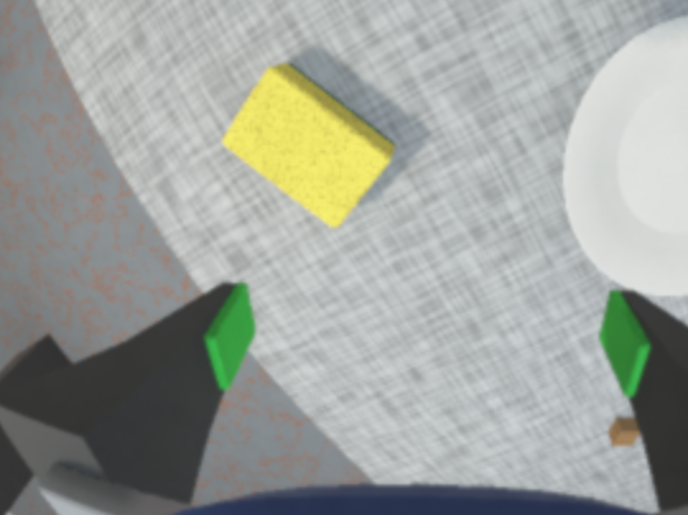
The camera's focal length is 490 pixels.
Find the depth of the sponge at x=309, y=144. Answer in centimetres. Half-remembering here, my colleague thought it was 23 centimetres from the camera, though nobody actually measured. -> 29.9 cm
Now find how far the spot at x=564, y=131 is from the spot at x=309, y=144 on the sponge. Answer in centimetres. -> 17.2 cm
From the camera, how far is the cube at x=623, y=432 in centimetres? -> 38.9 cm
